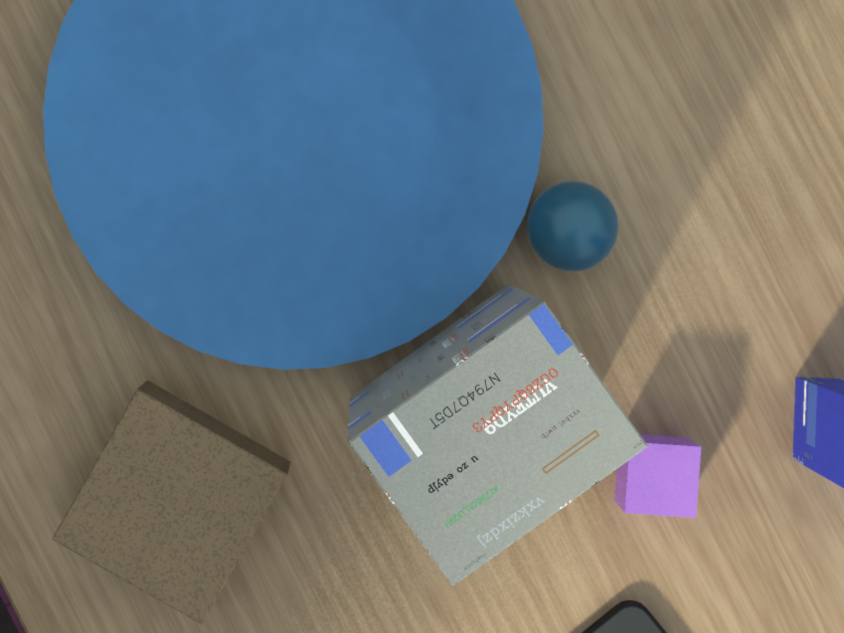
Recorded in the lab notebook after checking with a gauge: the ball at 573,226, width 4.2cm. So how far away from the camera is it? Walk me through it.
Actual size = 4.2 cm, as given
Opposite edges: (527, 226), (617, 226)
Size in the image = 617 - 527 = 90 px
Focal length ~ 1750 px
Depth = focal length * actual size / size in the image = 1750 * 4.2 / 90 = 81.7 cm
